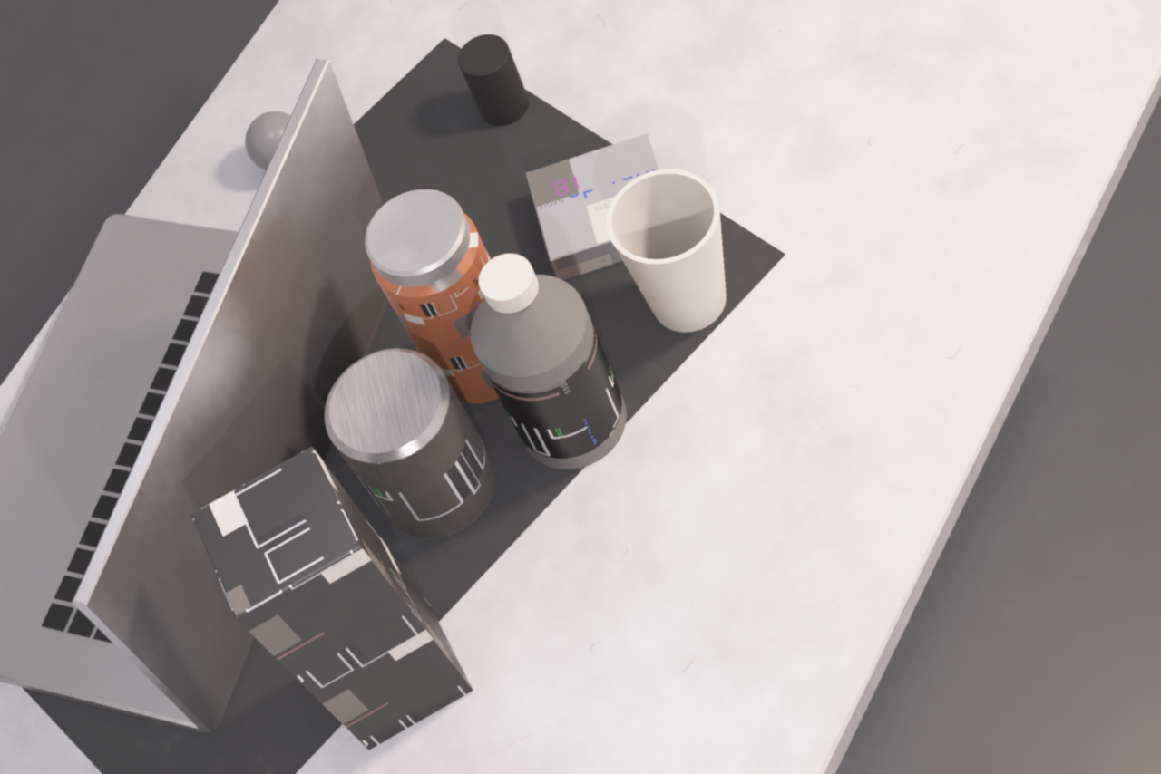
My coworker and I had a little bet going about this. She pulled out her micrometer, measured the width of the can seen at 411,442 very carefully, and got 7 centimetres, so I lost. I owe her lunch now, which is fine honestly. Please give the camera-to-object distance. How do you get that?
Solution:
Physical size = 7.0 cm (given)
Opposite edges: (359, 479), (464, 409)
Size in pixels = sqrt((464 - 359)^2 + (479 - 409)^2) = 126 px
Focal length ≈ 1790 px
Depth = focal length * physical size / size in pixels = 1790 * 7.0 / 126 = 99.4 cm
